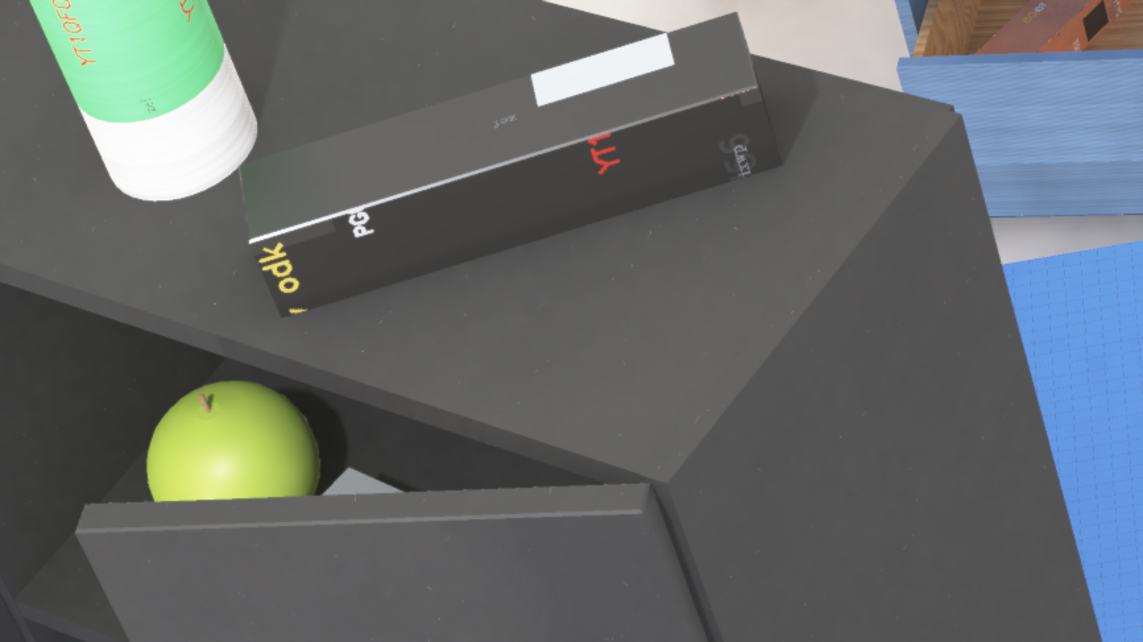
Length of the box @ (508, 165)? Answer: The overall length of the box @ (508, 165) works out to 0.19 metres.
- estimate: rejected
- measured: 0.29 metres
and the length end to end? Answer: The longest visible dimension of the box @ (508, 165) is 0.29 metres.
